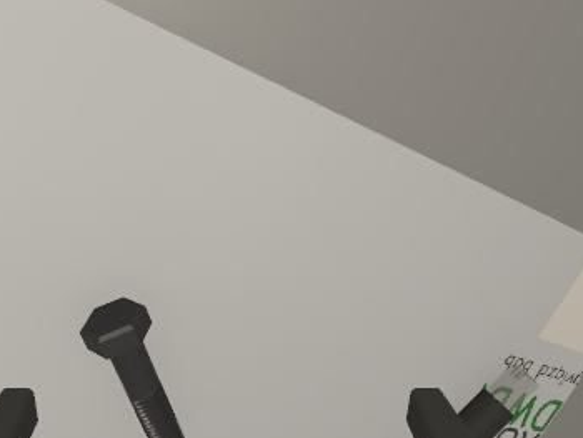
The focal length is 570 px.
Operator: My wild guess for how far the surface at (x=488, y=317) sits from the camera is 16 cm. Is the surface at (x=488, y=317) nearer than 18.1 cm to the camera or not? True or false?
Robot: false
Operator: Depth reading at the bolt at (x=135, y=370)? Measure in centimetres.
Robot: 14.7 cm
